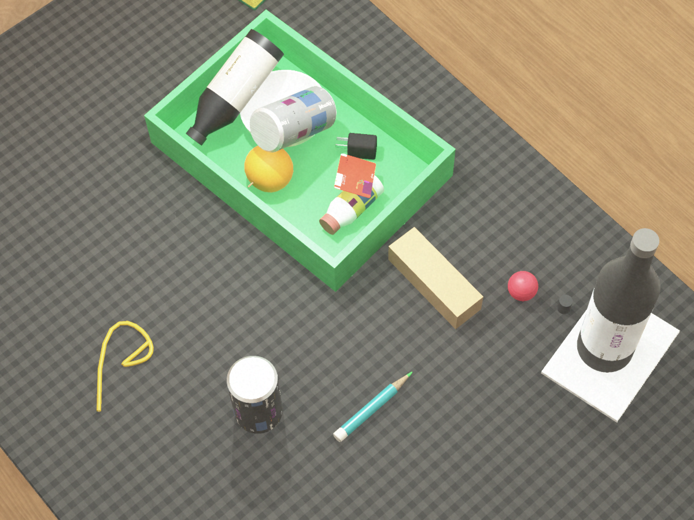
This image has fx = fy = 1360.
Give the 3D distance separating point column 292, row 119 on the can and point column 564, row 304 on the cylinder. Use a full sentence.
Measured point to point, point column 292, row 119 on the can and point column 564, row 304 on the cylinder are 46 cm apart.

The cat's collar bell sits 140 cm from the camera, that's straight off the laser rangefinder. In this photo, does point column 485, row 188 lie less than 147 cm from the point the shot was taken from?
no

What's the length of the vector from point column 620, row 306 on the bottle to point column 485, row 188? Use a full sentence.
Taking depth into account, point column 620, row 306 on the bottle and point column 485, row 188 are 44 cm apart.

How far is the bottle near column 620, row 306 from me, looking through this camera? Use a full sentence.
The depth at the bottle near column 620, row 306 is 163 cm.

